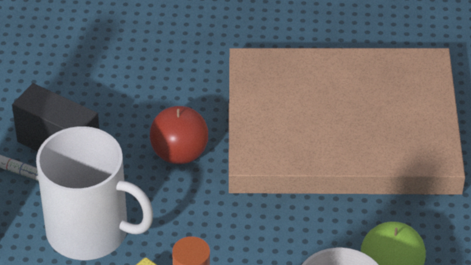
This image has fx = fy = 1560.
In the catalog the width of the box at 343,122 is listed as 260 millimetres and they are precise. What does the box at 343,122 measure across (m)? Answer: 0.26 m
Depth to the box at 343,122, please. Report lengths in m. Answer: 1.79 m
